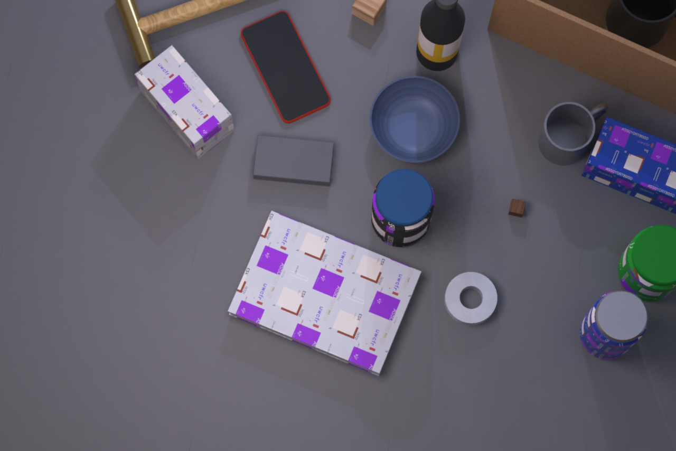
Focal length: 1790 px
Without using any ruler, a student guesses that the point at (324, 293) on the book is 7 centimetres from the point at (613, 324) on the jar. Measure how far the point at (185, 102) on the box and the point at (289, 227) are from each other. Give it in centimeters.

22

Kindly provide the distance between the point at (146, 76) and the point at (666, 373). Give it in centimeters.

82

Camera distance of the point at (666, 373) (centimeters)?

245

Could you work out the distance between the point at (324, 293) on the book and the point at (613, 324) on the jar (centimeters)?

40

